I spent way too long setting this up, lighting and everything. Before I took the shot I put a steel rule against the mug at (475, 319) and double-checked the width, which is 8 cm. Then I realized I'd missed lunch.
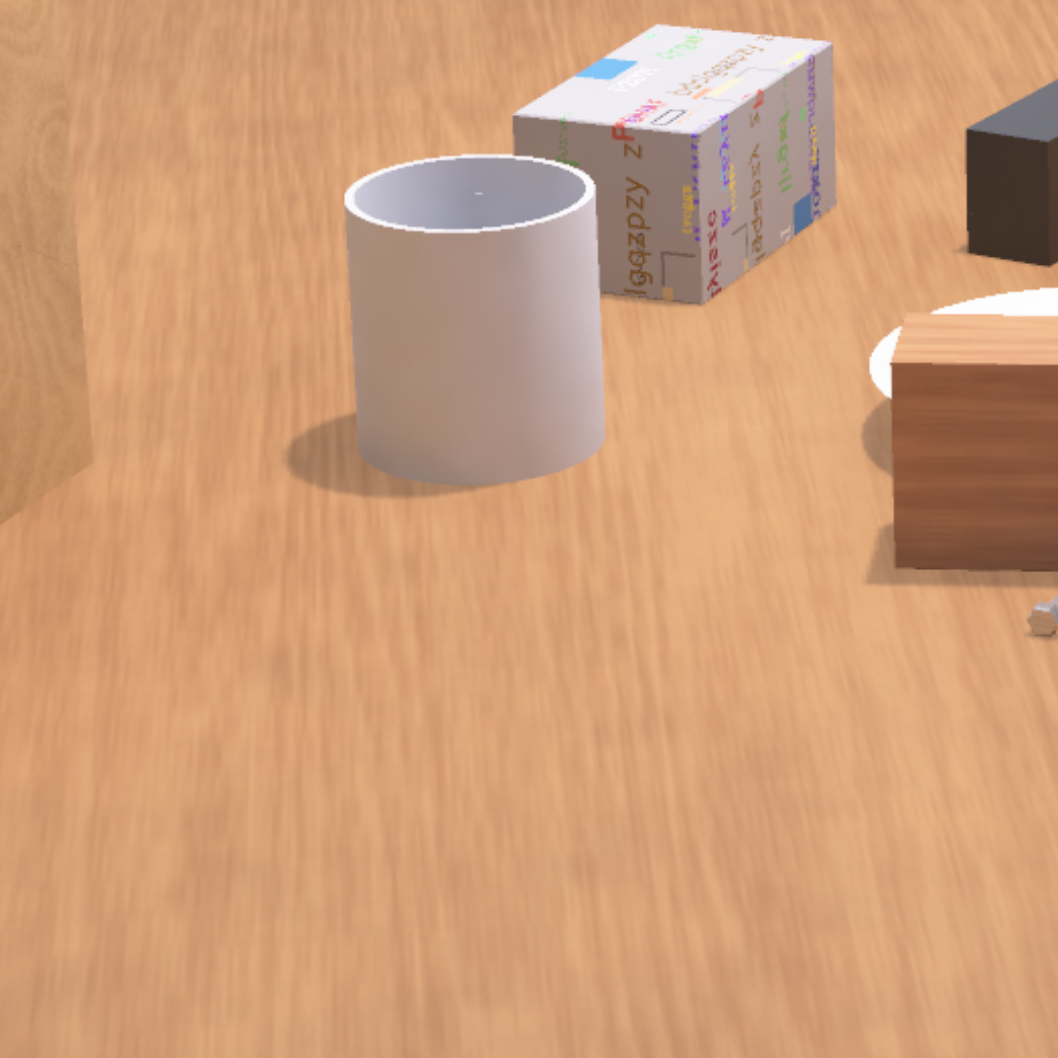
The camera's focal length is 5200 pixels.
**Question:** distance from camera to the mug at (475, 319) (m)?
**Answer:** ~1.67 m

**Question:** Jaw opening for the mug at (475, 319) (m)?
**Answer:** 0.08 m

